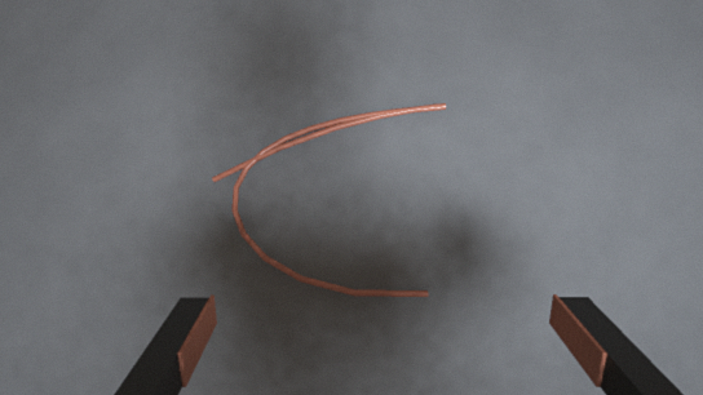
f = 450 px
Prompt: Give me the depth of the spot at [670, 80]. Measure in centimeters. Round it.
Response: Estimated at 26 centimeters.

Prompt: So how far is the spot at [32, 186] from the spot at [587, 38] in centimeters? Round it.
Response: It's about 37 centimeters.

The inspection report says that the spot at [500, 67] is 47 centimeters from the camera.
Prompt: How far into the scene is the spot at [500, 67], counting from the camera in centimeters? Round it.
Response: The camera is 47 centimeters from the spot at [500, 67].

